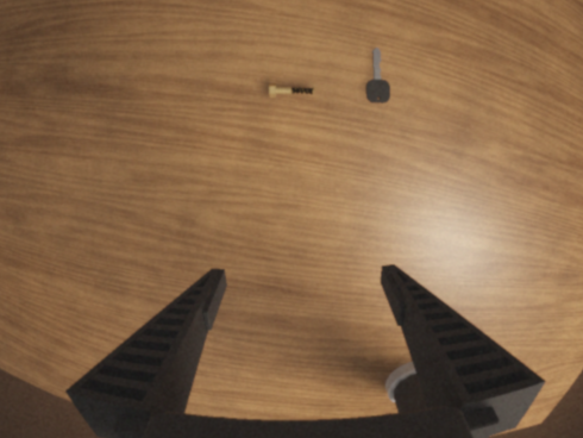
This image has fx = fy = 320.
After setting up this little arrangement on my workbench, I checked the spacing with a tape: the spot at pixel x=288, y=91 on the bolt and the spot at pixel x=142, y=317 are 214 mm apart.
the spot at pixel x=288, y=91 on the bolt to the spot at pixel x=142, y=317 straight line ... 214 mm.
